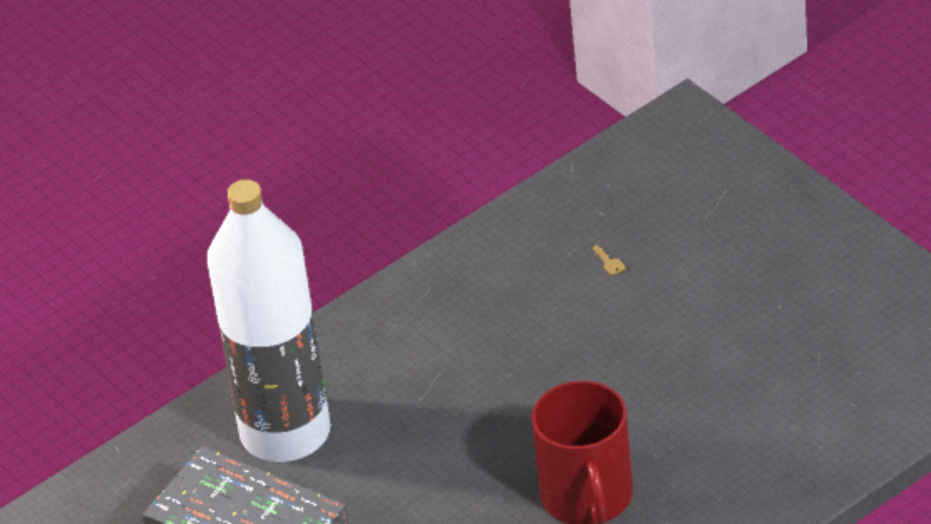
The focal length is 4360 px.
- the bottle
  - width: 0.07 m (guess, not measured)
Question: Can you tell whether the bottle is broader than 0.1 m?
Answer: no

